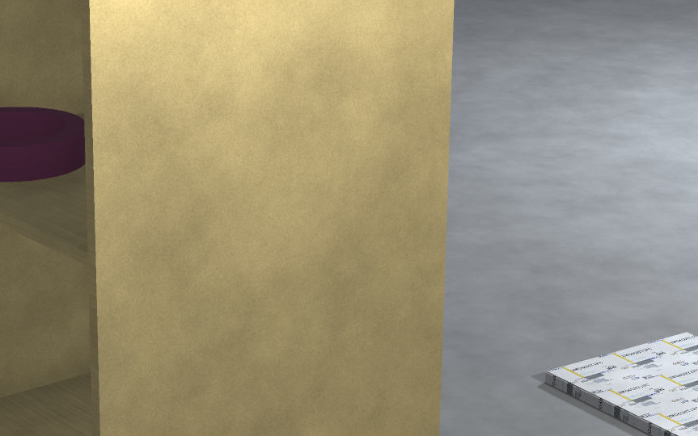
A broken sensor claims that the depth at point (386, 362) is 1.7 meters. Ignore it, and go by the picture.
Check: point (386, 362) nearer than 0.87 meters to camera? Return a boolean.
false

